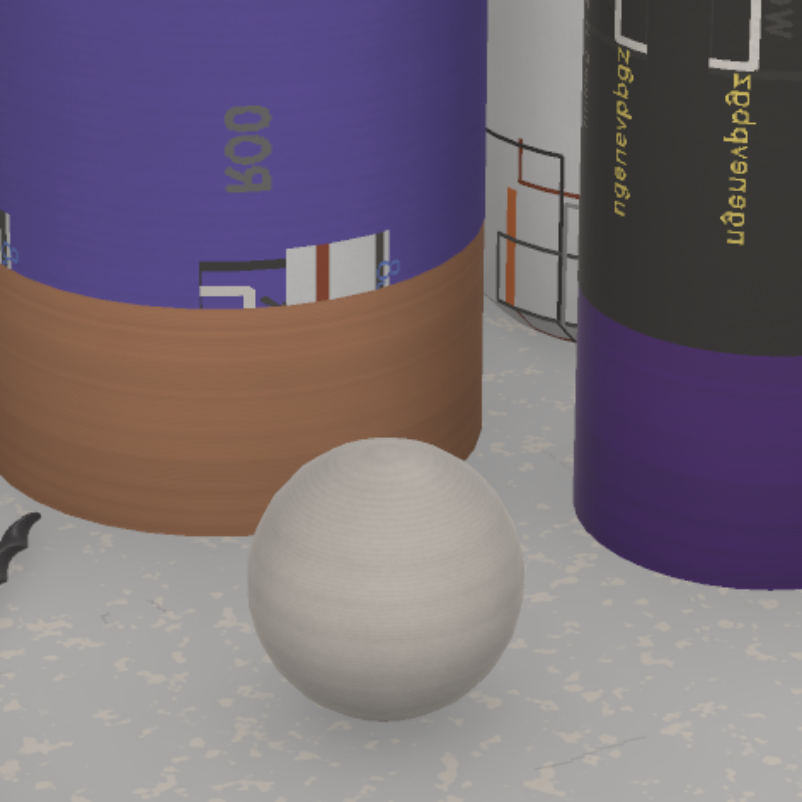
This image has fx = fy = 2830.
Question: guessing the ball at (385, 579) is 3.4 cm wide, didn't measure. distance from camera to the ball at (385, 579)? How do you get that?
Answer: Physical size ≈ 3.9 cm
Opposite edges: (286, 678), (484, 481)
Size in pixels = √((484 - 286)² + (678 - 481)²) = 279 px
Distance = focal length · physical size / size in pixels = 2830 · 3.9 / 279 = 39.6 cm
